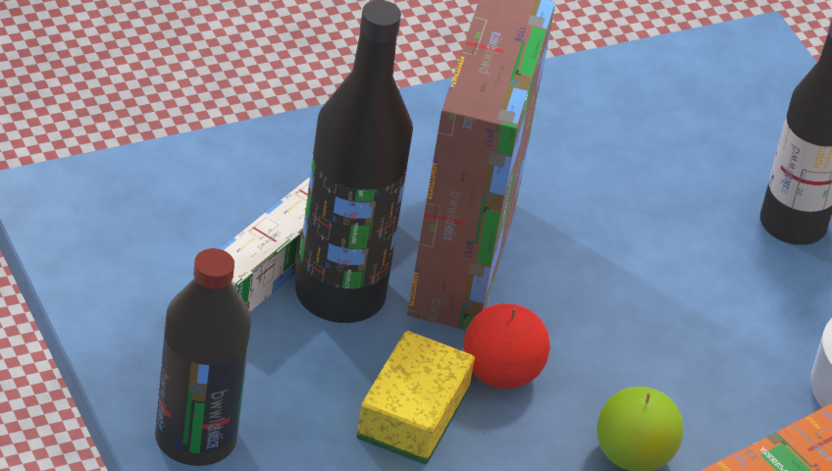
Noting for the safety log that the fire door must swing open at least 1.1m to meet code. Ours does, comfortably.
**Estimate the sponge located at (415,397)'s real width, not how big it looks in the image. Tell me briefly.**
The sponge located at (415,397) measures 0.07m across.

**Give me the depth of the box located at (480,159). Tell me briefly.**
The depth of the box located at (480,159) is 2.5m.

